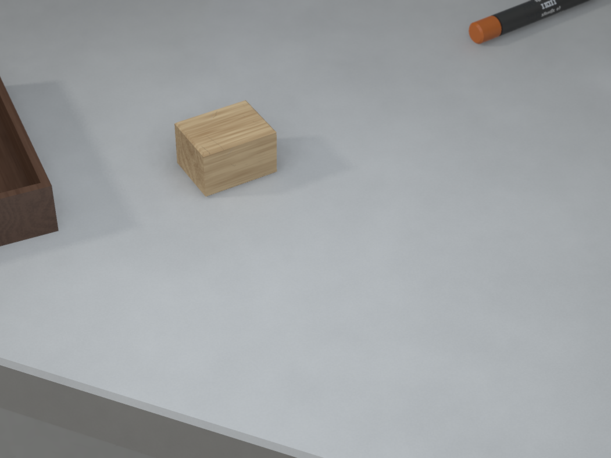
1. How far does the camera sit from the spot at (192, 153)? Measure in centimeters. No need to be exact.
About 58 centimetres.
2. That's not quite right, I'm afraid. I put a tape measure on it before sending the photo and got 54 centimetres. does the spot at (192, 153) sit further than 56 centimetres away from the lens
no
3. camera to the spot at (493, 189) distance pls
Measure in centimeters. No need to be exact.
It's 55 centimetres away.
